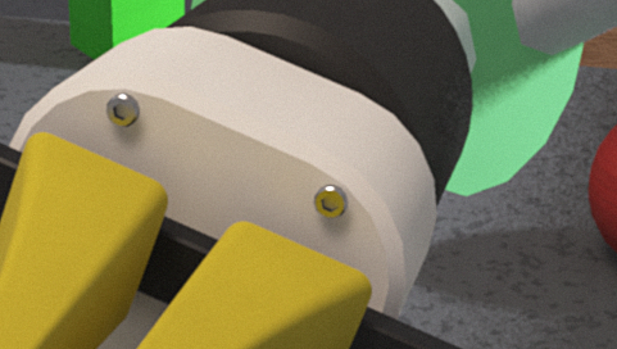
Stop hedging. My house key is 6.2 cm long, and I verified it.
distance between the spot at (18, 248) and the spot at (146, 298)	4.4 cm
